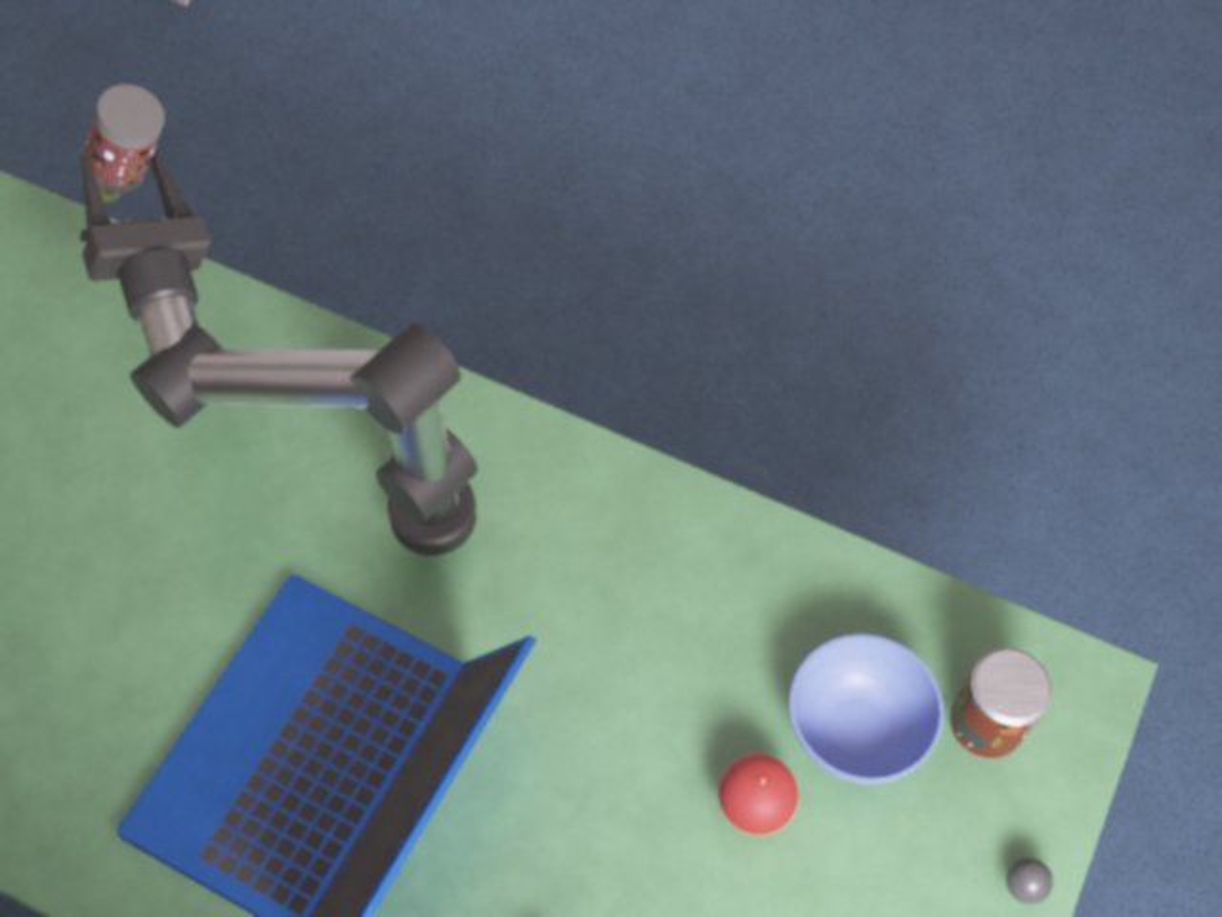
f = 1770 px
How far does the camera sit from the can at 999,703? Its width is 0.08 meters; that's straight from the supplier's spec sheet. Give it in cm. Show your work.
Real span ~ 8.0 cm (from the question)
Edge pixels: (965, 682), (1034, 724)
Span in the image = sqrt((1034 - 965)**2 + (724 - 682)**2) = 81 px
Distance = focal length * real span / span in the image = 1770 * 8.0 / 81 = 174.8 cm
